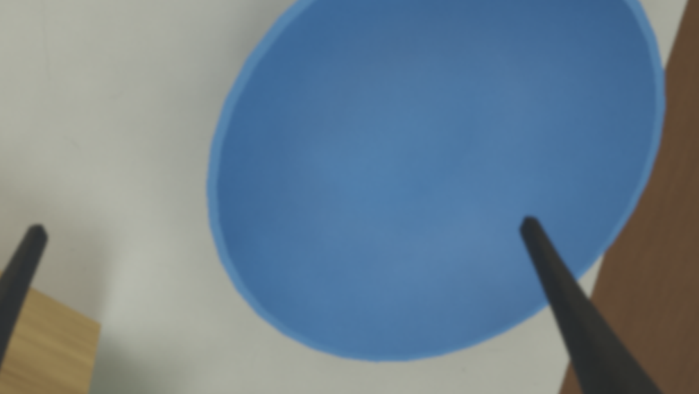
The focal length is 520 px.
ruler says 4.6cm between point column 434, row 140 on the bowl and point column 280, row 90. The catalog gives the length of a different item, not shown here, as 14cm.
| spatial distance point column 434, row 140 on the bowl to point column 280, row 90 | 4.6cm |
